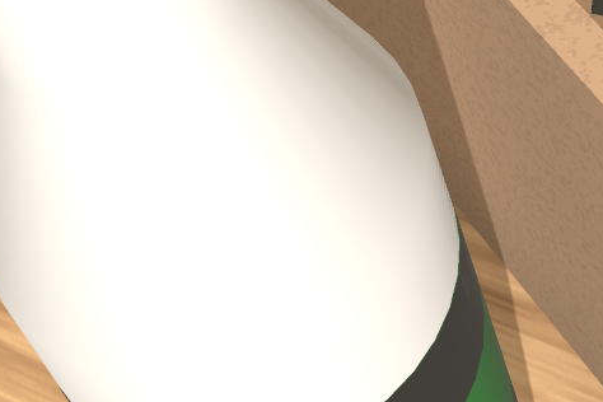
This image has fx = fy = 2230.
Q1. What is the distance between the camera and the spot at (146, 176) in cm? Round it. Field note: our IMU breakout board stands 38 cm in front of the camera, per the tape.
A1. 26

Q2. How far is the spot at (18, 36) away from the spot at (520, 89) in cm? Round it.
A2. 12

